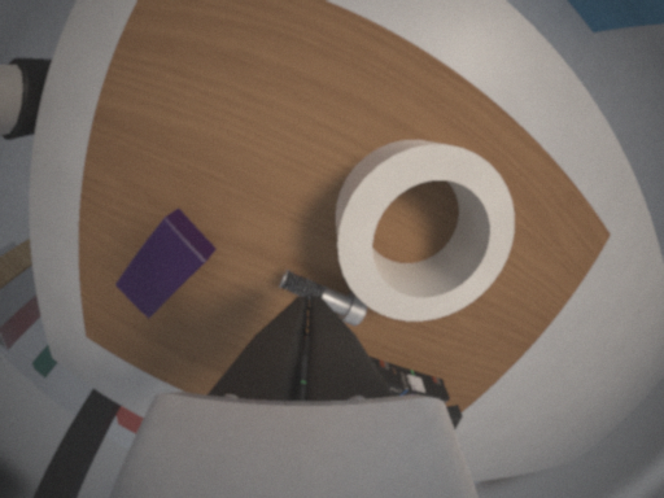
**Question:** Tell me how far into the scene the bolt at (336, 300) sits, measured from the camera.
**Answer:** Roughly 21 centimeters

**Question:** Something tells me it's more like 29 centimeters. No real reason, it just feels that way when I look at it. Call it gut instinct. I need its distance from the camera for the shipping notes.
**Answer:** Roughly 21 centimeters

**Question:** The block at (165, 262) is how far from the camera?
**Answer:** Roughly 19 centimeters

